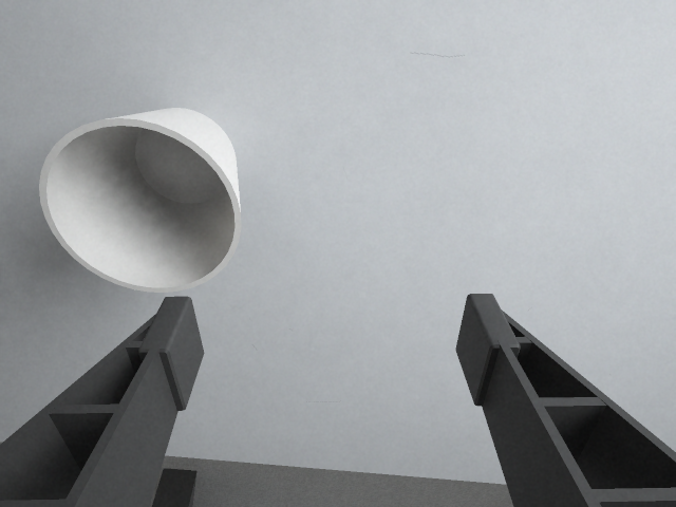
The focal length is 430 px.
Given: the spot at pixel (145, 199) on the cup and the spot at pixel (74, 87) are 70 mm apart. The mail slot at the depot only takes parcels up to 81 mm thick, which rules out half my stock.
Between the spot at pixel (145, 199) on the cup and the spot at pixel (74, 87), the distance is 70 mm.
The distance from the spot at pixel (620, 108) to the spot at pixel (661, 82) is 25 mm.
